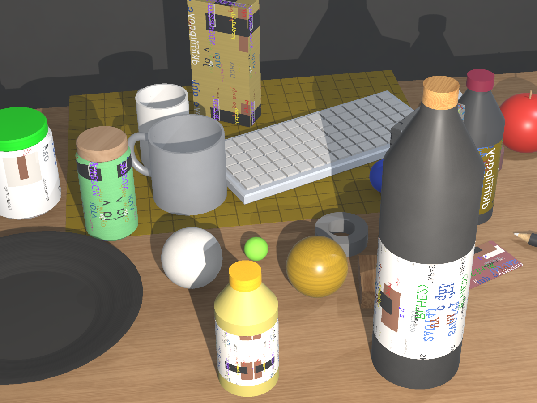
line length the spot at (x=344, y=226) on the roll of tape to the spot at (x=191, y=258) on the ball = 208 mm
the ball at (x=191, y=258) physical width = 65 mm
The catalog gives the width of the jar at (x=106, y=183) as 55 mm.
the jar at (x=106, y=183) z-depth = 1043 mm
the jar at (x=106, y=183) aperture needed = 55 mm
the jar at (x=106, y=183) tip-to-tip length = 123 mm
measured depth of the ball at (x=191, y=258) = 988 mm
